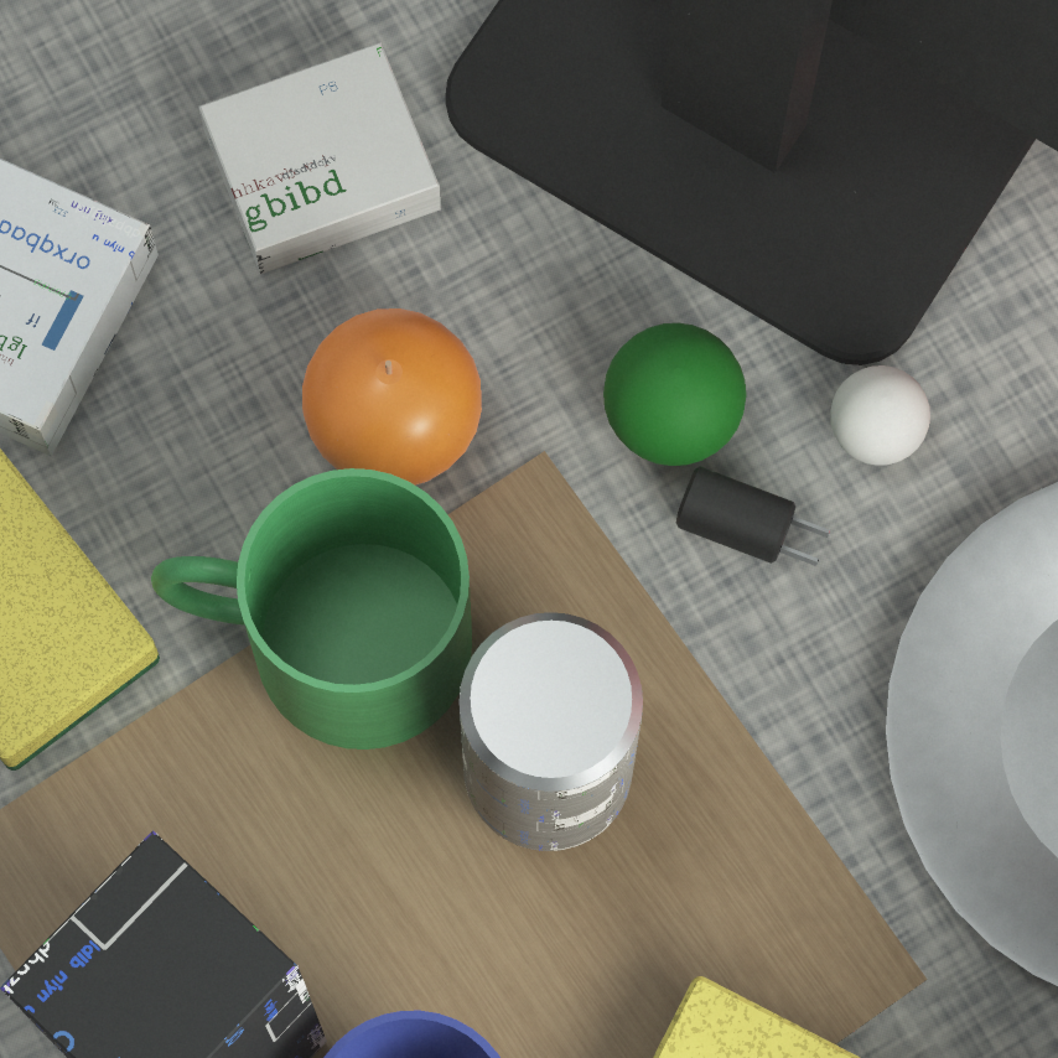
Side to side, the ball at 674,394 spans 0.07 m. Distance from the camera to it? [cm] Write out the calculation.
Real size ≈ 7.0 cm (your figure)
Edge pixels: (625, 444), (724, 345)
Apparent size = √((724 − 625)² + (444 − 345)²) = 140 px
Focal length ≈ 3420 px
Depth = focal length × real size / apparent size = 3420 × 7.0 / 140 = 171.0 cm
